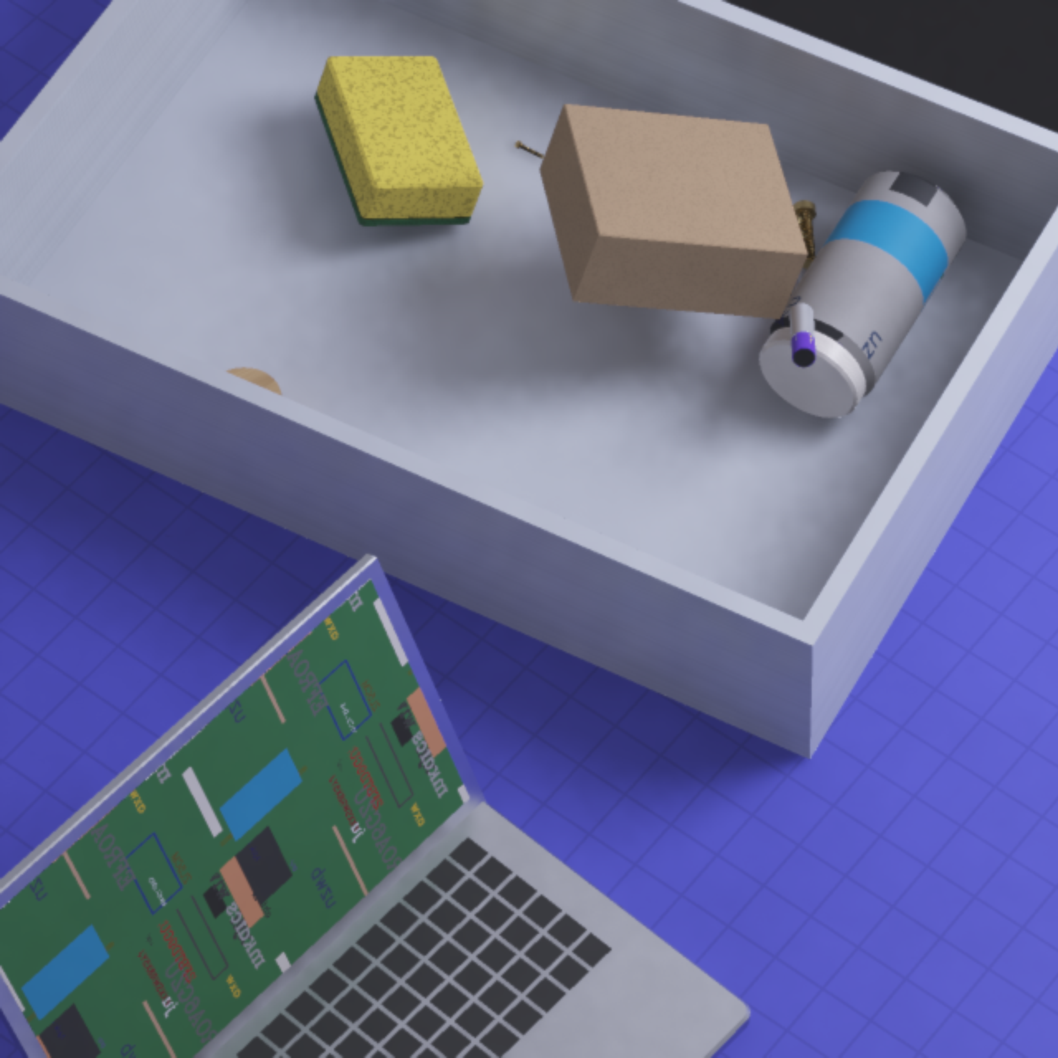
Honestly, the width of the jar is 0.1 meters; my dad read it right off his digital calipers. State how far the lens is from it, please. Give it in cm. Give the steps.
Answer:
Physical size ≈ 10.0 cm, as given
Endpoints: (812, 261), (912, 326)
Size in pixels = √((912 − 812)² + (326 − 261)²) = 119 px
Focal length ≈ 4610 px
Distance from the camera = focal length × physical size / size in pixels = 4610 × 10.0 / 119 = 387.4 cm
